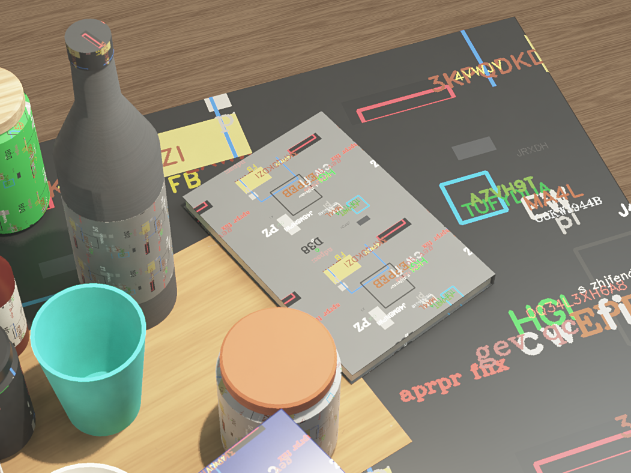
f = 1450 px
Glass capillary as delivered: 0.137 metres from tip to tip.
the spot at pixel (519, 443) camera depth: 1.102 metres.
